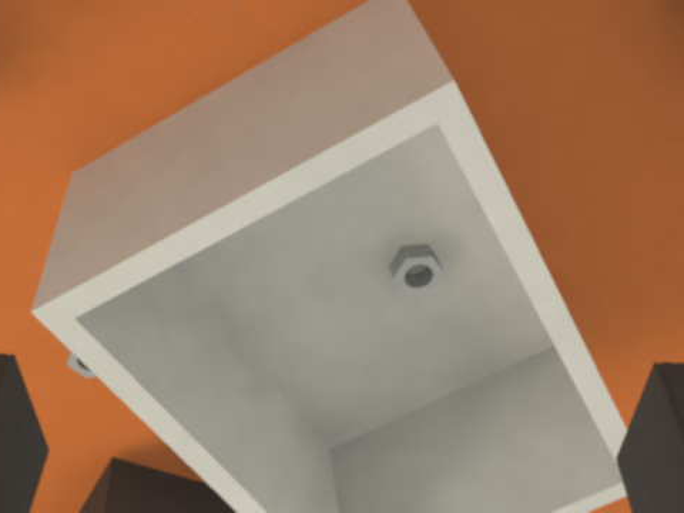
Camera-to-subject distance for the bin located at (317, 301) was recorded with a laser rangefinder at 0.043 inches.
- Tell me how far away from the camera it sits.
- It looks closer to 12 inches, so I'd double-check that 0.043 inches.
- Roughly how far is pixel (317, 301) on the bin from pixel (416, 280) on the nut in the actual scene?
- That's roughly 1.5 inches.
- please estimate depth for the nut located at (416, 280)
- Maybe 11.8 inches.
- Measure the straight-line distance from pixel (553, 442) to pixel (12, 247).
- It's about 7.9 inches.
